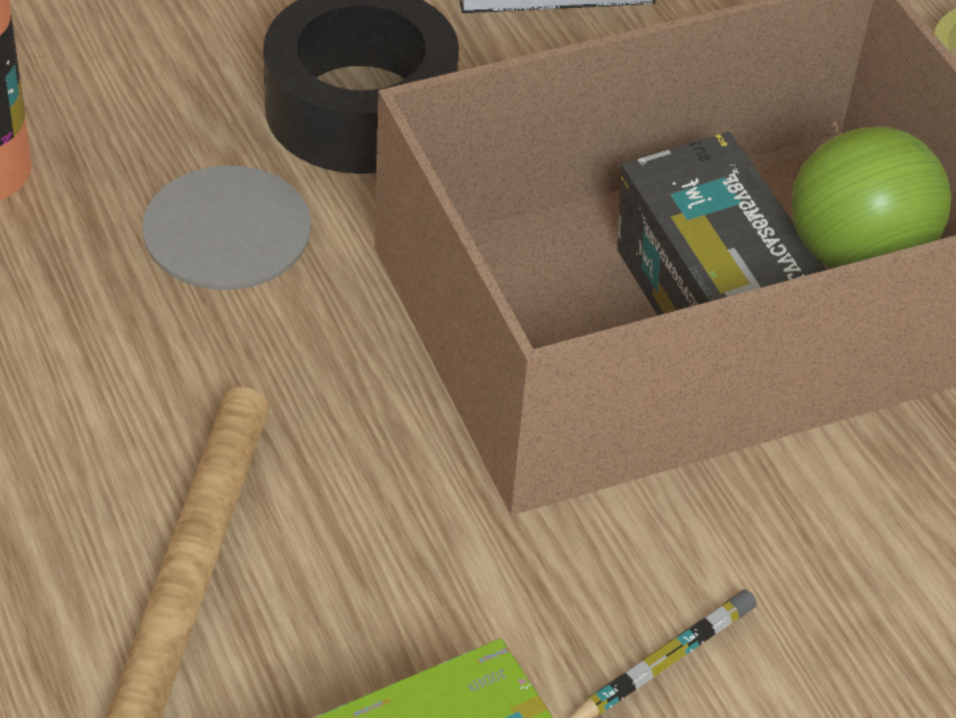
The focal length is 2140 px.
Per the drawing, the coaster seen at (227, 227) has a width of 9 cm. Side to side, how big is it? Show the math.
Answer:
Physical span = 9.0 cm, as given
Answer: 9.0 cm
